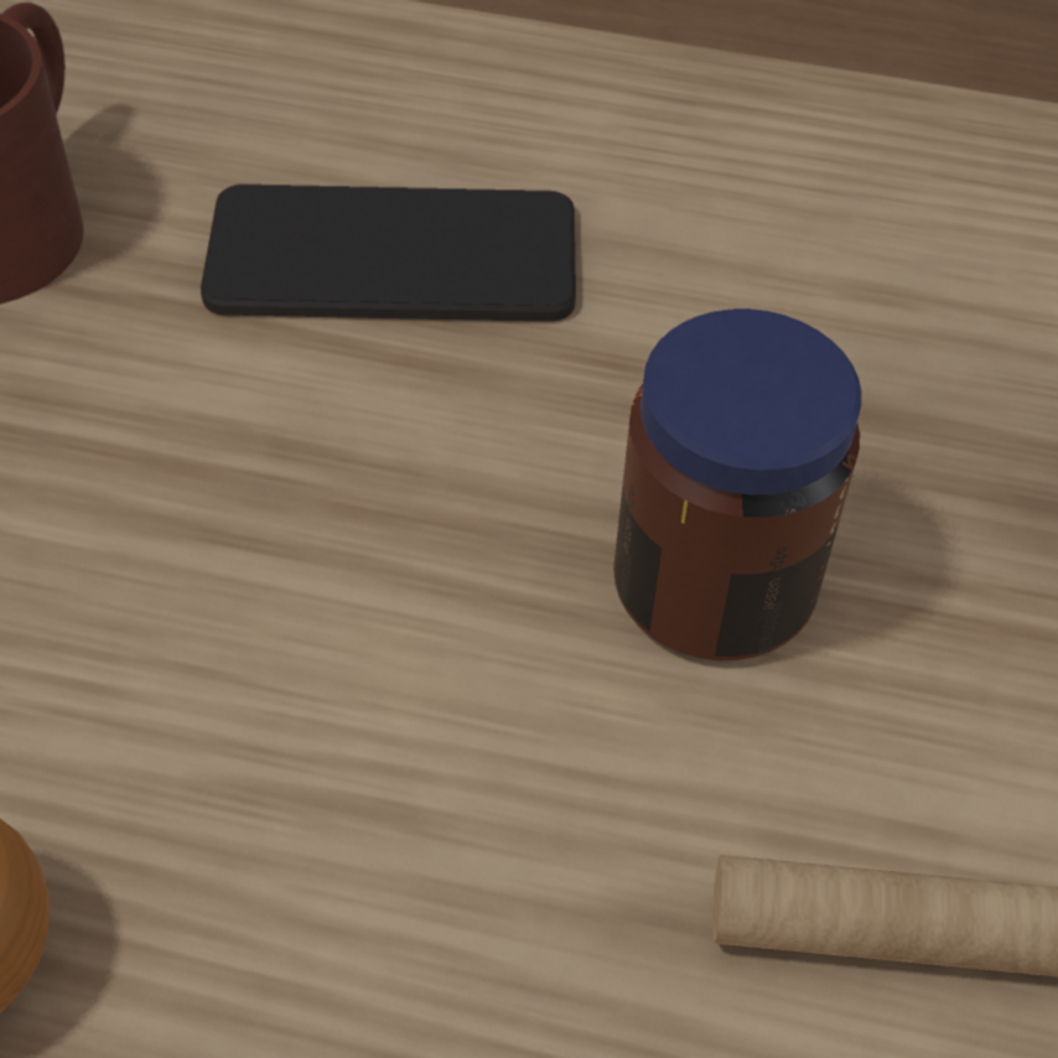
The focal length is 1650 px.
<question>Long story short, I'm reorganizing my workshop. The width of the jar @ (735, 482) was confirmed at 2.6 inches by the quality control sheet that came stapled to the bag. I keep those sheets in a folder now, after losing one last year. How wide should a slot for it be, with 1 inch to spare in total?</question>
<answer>3.6 inches</answer>
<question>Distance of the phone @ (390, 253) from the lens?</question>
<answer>25.3 inches</answer>
